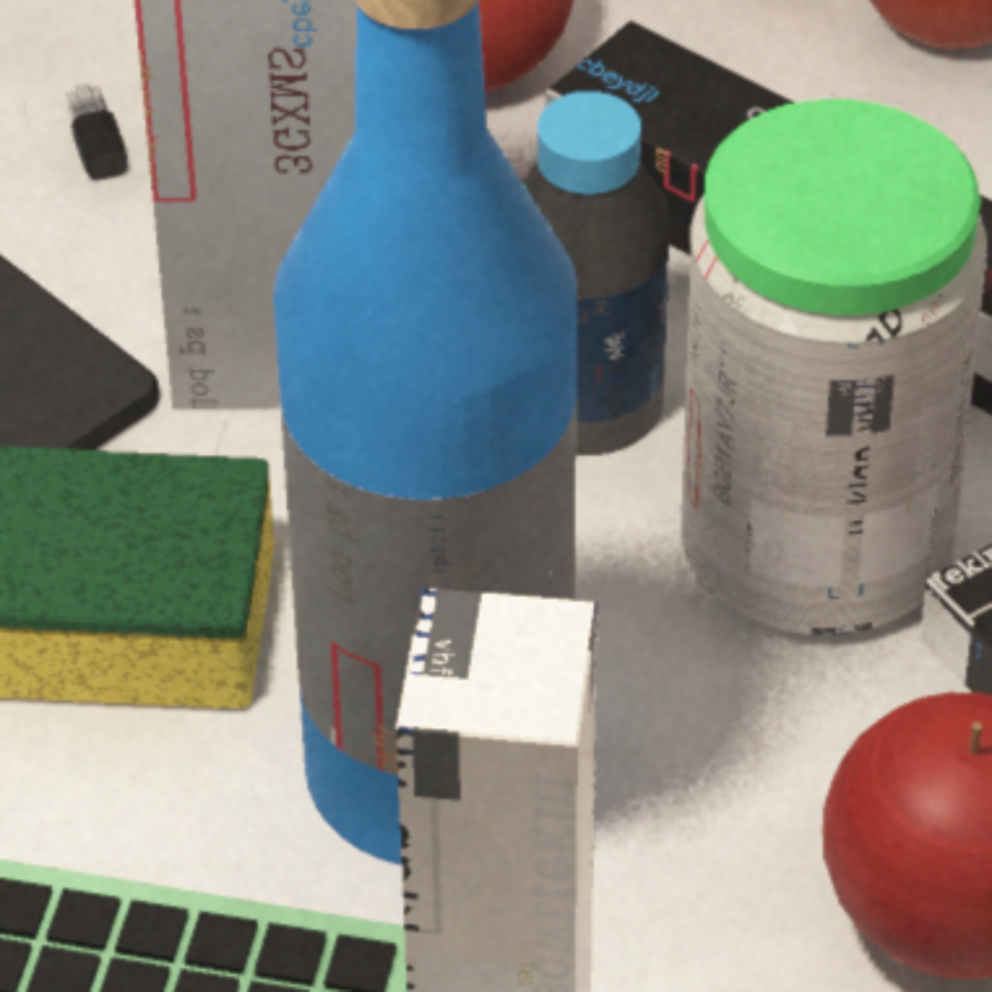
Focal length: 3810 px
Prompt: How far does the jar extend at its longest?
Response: 15.8 cm, roughly.

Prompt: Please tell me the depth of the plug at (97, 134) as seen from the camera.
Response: It's 125.6 cm away.

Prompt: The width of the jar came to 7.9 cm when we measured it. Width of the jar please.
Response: 7.9 cm

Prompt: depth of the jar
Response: 103.5 cm.

